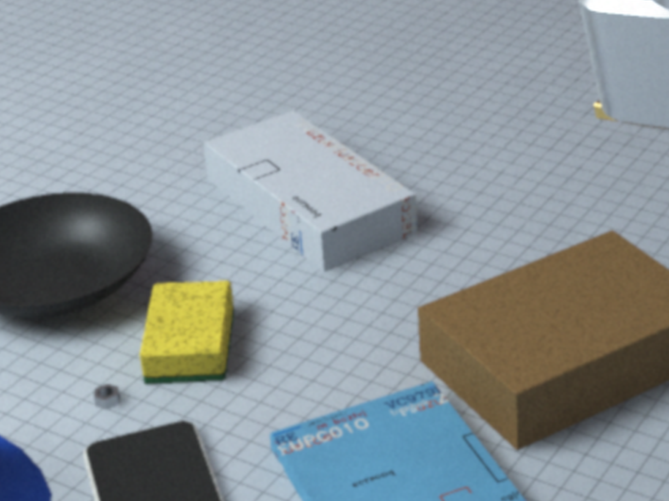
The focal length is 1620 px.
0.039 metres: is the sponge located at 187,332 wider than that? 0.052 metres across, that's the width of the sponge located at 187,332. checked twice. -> Yes.
